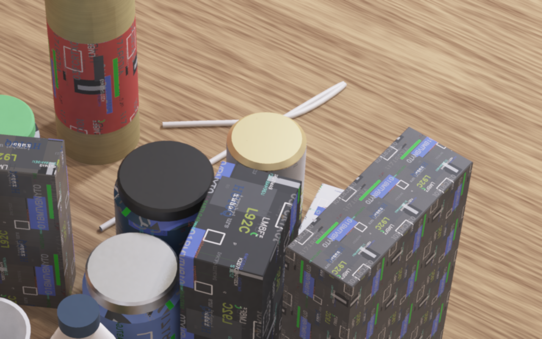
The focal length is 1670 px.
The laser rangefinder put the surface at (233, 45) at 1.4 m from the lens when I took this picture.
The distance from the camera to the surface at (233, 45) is 1.4 m.
